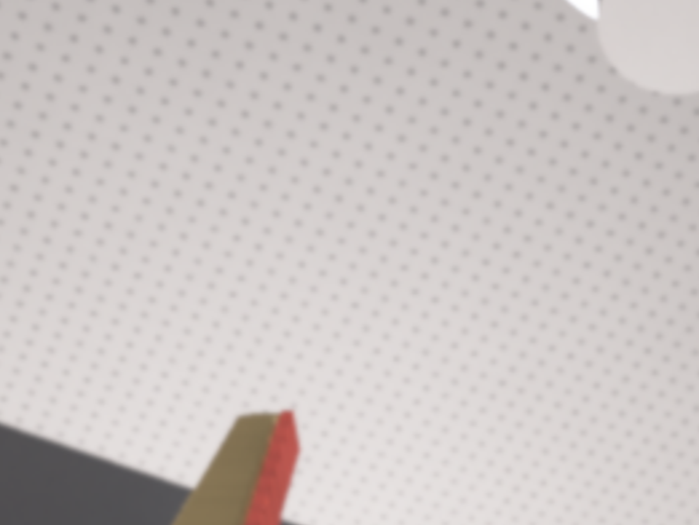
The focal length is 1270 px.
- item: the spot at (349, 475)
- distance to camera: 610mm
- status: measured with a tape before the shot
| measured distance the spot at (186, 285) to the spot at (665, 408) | 216mm |
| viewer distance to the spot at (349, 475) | 610mm |
